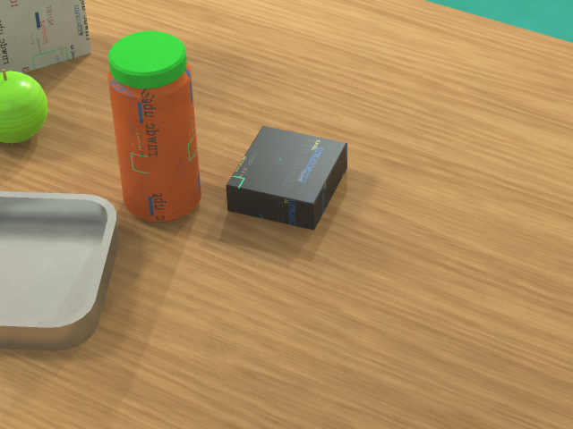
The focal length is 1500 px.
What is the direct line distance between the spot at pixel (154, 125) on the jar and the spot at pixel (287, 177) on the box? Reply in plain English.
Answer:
The spot at pixel (154, 125) on the jar and the spot at pixel (287, 177) on the box are 12.5 centimetres apart.
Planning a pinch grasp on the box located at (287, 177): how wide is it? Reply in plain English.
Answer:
In reality, the box located at (287, 177) is 8 centimetres wide.
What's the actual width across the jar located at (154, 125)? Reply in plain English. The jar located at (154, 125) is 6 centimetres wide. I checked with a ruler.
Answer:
Edge to edge, the jar located at (154, 125) spans 6 centimetres.
